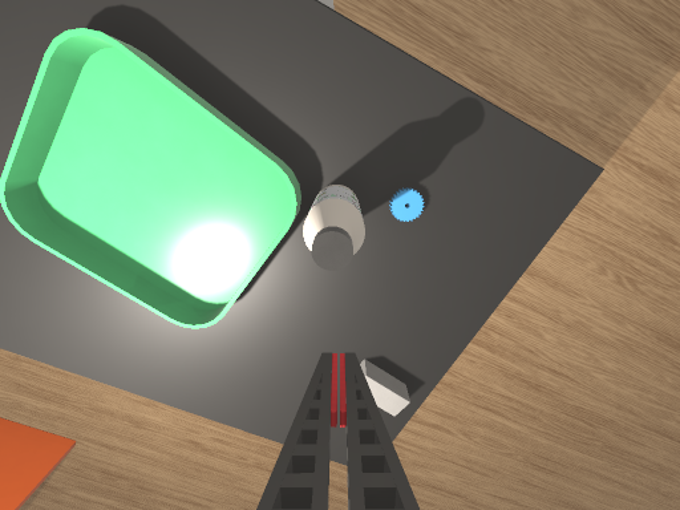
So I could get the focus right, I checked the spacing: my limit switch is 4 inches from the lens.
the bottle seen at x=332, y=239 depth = 8 inches
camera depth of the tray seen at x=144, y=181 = 13 inches
